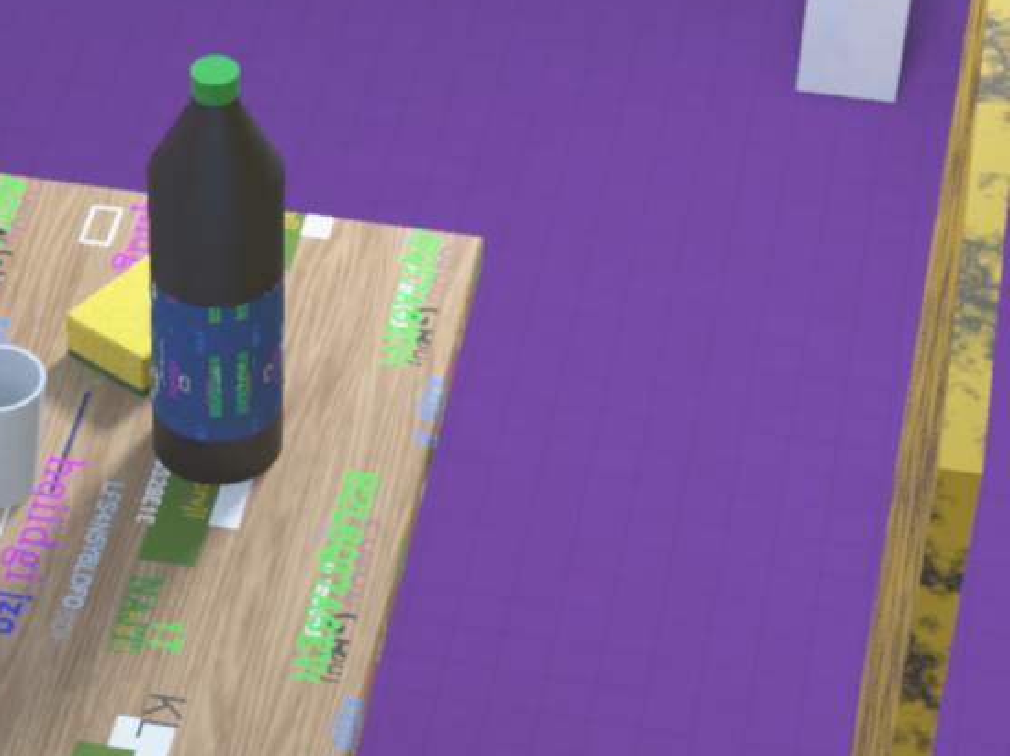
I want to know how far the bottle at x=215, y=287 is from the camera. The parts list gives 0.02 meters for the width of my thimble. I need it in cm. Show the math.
Physical span ≈ 8.6 cm
Opposite edges: (149, 270), (283, 270)
Span in the image = 283 - 149 = 134 px
Focal length ≈ 3650 px
Depth = focal length * physical span / span in the image = 3650 * 8.6 / 134 = 234.3 cm
